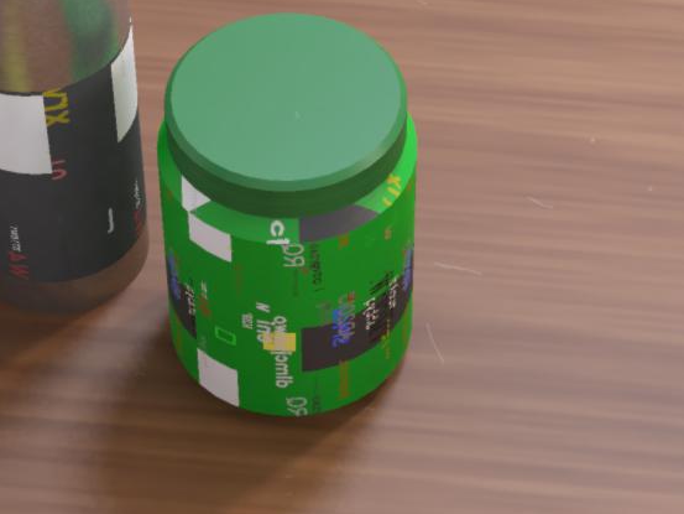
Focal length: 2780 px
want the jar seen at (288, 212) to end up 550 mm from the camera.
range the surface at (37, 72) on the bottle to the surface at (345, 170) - 90 mm.
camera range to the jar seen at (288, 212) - 737 mm.
